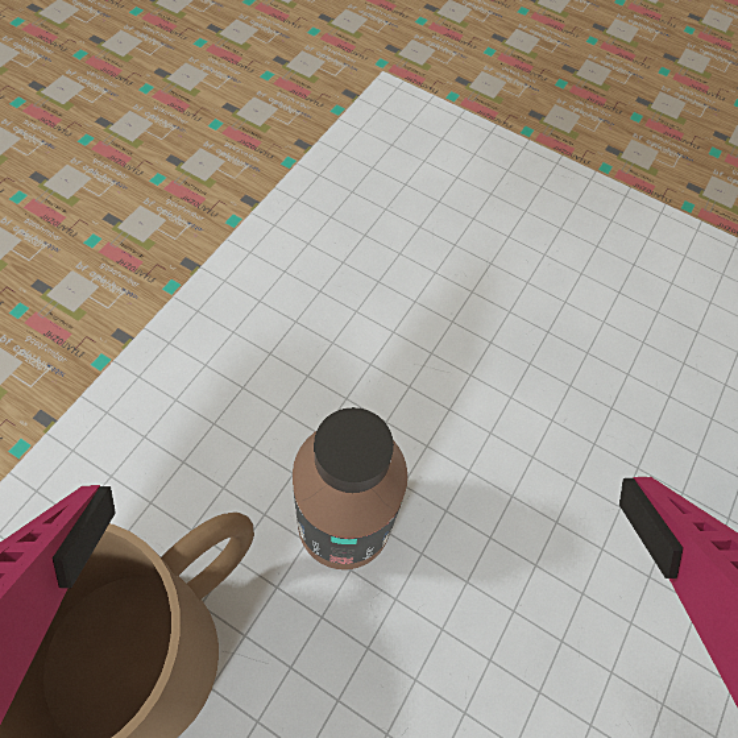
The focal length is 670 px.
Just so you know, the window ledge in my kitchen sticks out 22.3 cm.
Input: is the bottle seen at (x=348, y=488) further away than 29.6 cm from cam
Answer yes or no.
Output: No
